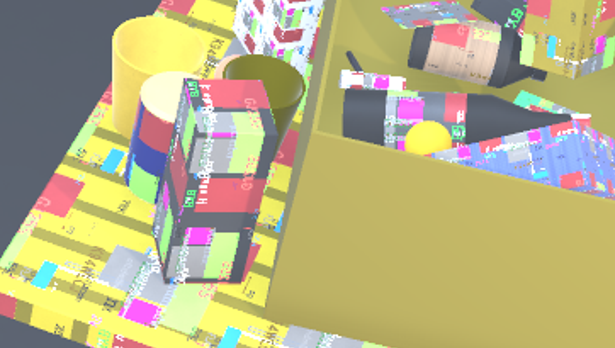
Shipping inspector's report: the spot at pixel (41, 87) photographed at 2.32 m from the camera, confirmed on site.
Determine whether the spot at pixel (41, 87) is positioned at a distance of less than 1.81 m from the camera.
no
